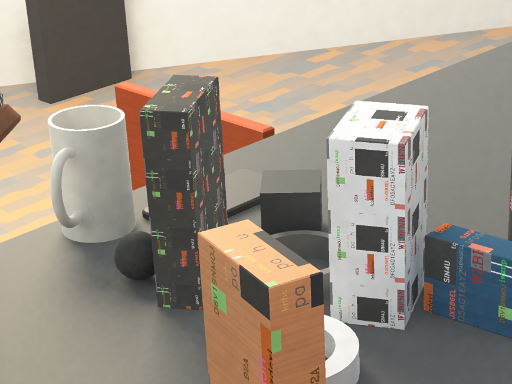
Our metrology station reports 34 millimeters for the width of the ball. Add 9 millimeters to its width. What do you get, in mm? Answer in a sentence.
Going by the figure you gave, it's 43 millimeters.

